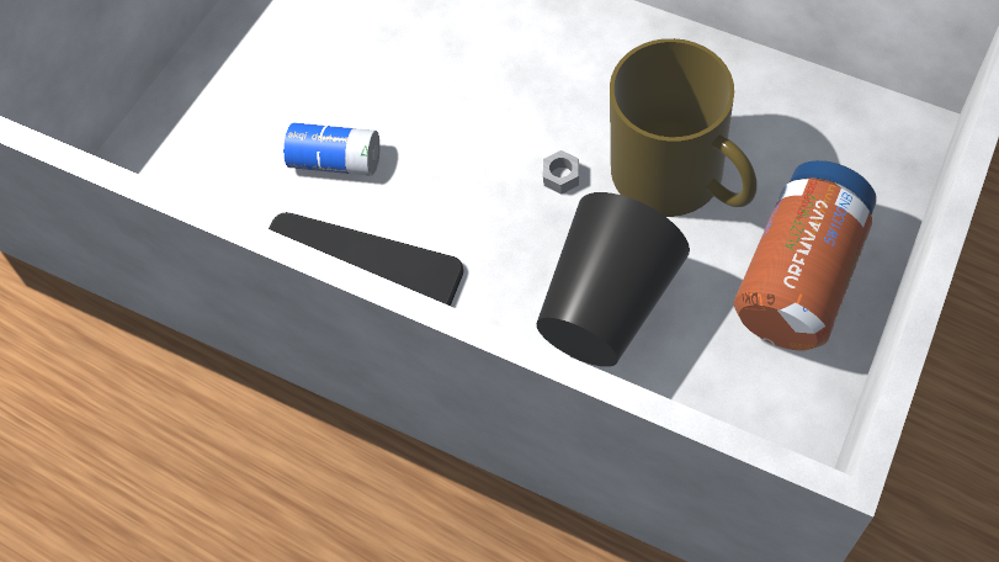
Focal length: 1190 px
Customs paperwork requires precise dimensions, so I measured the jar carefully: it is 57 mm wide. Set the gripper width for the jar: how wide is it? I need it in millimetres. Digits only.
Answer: 57
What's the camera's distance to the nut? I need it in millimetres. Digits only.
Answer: 776
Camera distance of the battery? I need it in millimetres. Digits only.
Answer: 755
